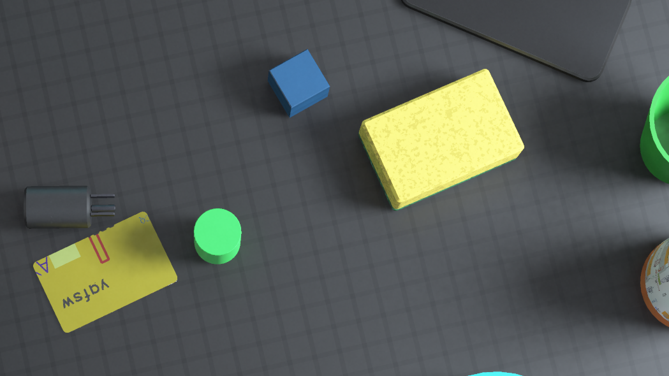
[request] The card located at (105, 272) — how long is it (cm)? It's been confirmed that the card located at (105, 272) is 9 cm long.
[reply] 9 cm.
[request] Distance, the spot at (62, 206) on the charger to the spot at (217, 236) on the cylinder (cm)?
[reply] 11 cm.
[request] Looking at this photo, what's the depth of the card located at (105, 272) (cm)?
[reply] 140 cm.
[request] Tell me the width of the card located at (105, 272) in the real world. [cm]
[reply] 6 cm.
